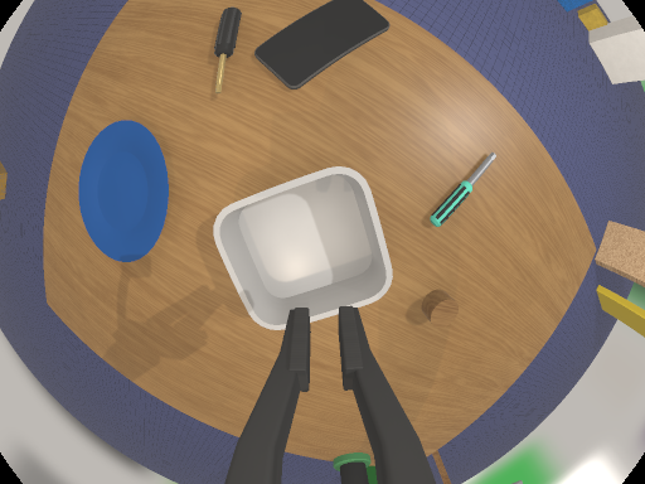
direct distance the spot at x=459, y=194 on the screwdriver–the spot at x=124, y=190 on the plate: 42 cm
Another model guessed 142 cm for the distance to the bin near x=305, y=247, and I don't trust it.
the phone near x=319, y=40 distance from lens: 20 cm
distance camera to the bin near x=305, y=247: 26 cm
